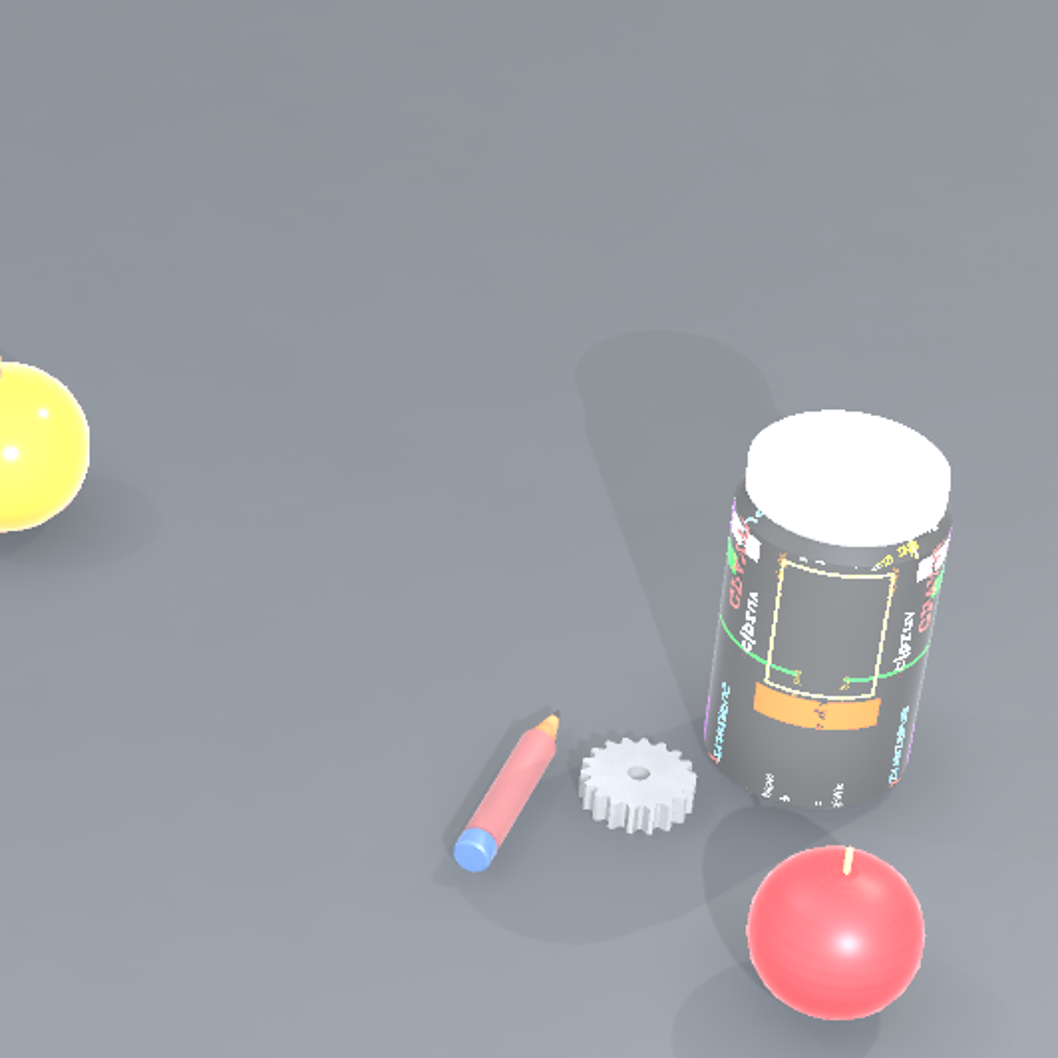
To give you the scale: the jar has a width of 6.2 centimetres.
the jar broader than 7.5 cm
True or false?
False

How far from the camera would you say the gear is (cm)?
82.6 cm

